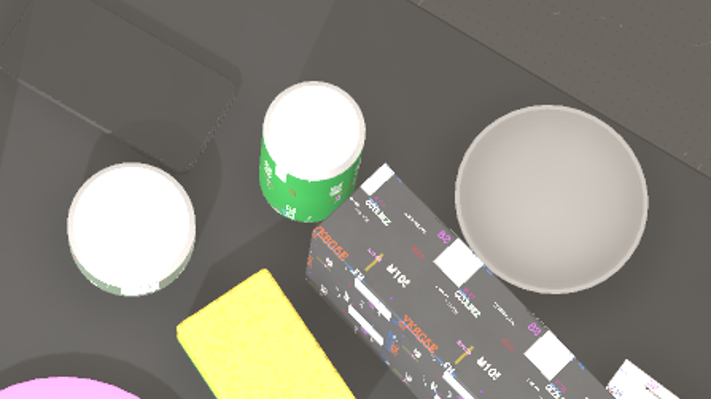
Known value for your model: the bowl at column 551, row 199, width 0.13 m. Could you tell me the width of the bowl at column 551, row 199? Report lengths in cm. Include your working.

True span ≈ 13.0 cm (given)
There's nothing to calculate: the width is 13.0 cm.
